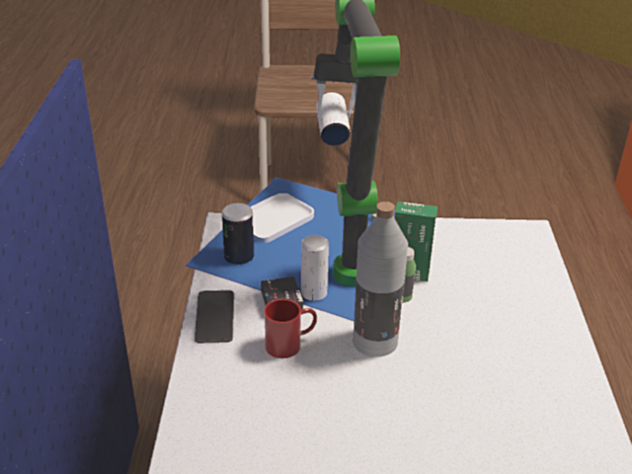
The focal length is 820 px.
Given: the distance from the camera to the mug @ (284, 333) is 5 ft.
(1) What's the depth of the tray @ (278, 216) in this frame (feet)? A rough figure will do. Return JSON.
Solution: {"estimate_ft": 6}
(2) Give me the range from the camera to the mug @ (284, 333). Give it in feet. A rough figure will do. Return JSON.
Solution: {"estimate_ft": 5}
